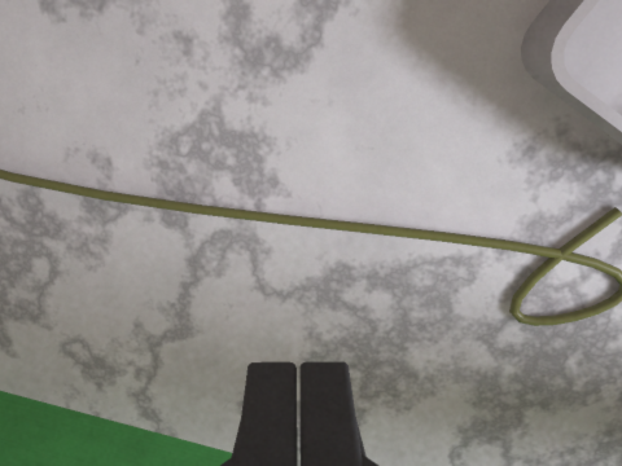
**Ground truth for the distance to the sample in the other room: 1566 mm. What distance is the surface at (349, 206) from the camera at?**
~351 mm

